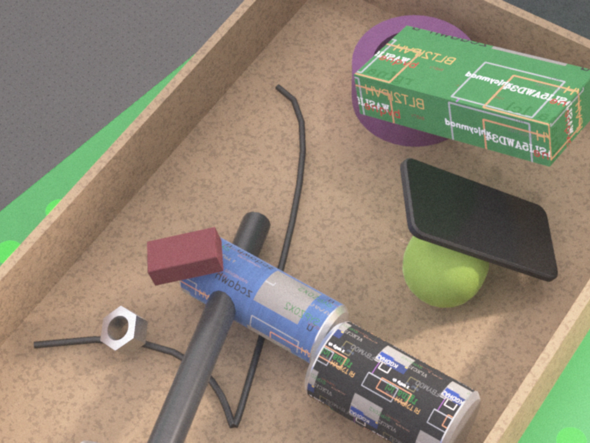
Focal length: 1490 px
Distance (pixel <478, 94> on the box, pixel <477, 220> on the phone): 10.2 centimeters
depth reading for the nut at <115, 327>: 120 centimeters
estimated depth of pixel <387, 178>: 129.4 centimeters
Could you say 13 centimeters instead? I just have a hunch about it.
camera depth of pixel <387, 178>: 129.4 centimeters
